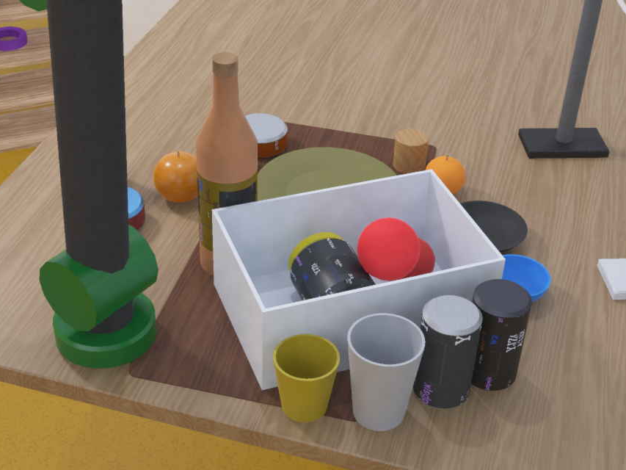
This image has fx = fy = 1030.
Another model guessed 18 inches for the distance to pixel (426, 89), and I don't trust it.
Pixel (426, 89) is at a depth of 70 inches.
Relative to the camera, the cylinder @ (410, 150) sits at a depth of 61 inches.
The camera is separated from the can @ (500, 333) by 45 inches.
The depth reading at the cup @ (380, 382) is 43 inches.
